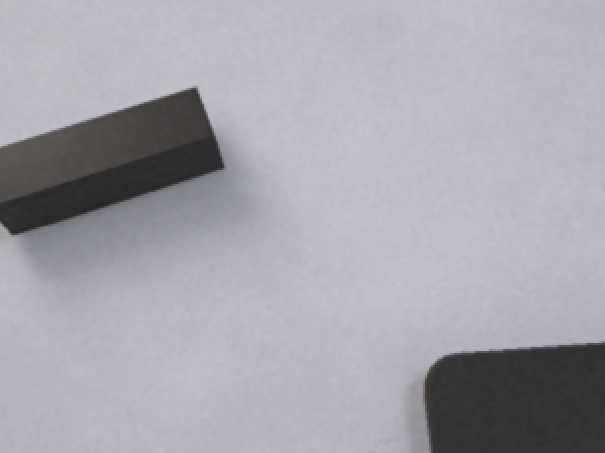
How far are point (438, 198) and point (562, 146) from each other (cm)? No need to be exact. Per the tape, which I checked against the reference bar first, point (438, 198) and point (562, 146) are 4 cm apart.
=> 4 cm.
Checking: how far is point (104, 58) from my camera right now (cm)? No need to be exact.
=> 24 cm.
